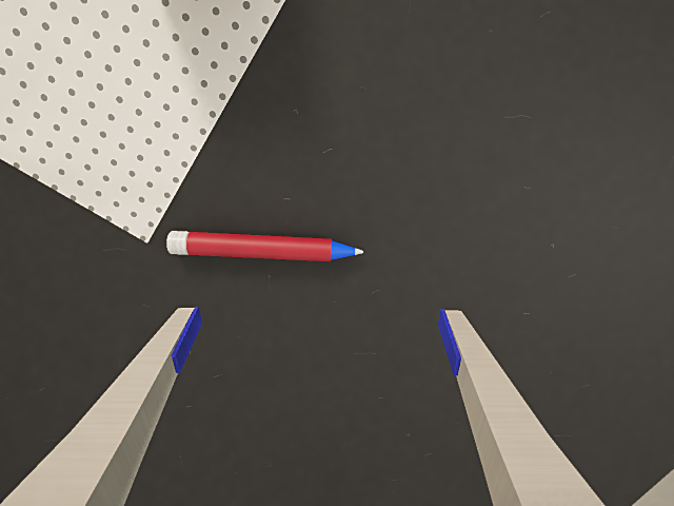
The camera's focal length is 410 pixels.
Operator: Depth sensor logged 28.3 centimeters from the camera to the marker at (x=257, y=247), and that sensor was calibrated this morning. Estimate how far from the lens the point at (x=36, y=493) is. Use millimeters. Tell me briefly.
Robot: The camera is separated from the point at (x=36, y=493) by 110 millimeters.
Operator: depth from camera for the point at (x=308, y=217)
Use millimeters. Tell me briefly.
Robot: The point at (x=308, y=217) sits 292 millimeters from the camera.
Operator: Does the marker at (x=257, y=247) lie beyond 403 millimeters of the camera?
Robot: no
